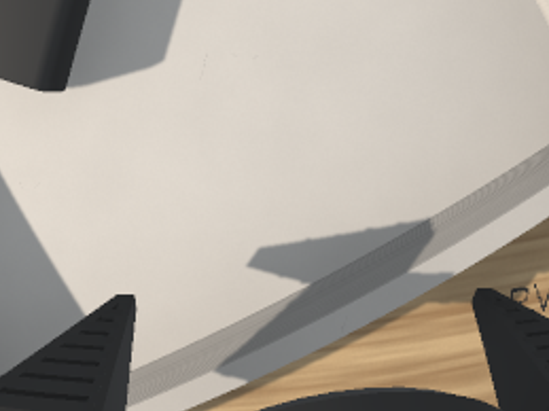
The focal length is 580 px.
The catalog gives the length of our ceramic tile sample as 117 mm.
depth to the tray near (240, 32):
141 mm
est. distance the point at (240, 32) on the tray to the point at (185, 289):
70 mm
